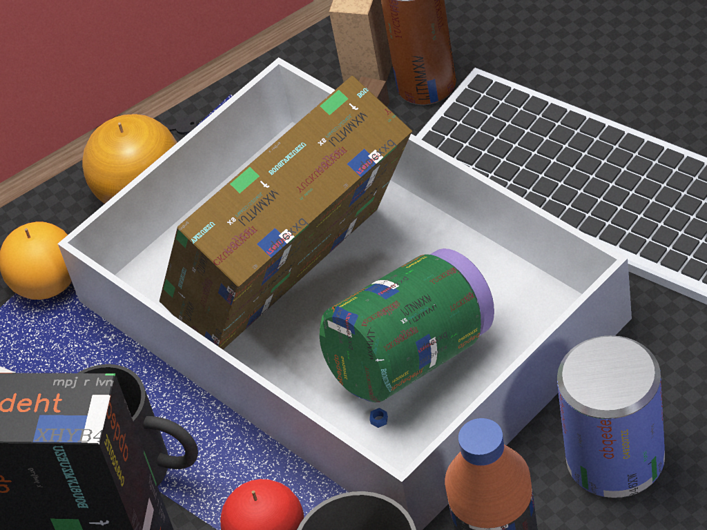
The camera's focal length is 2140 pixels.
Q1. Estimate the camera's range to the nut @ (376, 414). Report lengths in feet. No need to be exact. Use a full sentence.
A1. The camera is separated from the nut @ (376, 414) by 5 feet.

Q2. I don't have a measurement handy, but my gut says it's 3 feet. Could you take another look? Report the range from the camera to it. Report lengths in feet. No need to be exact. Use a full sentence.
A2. Seen from the camera, the nut @ (376, 414) lies at a depth of 5 feet.

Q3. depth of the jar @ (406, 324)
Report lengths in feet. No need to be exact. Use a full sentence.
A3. The camera sees the jar @ (406, 324) at a depth of 5 feet.

